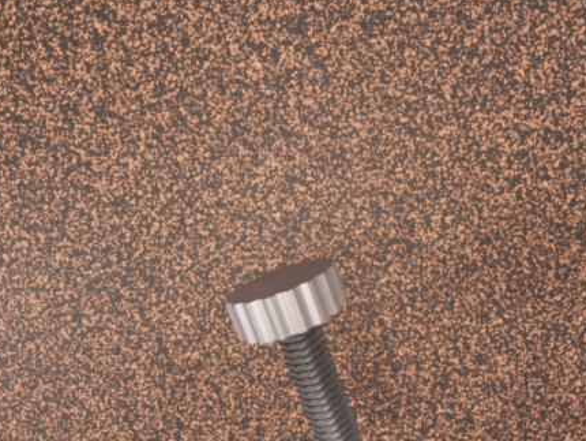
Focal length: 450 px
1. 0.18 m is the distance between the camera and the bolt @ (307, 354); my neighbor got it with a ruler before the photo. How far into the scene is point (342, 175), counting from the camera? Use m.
0.203 m
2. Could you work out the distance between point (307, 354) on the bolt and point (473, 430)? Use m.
0.103 m
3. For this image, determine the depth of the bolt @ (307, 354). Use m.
0.18 m
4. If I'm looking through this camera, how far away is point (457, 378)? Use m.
0.213 m
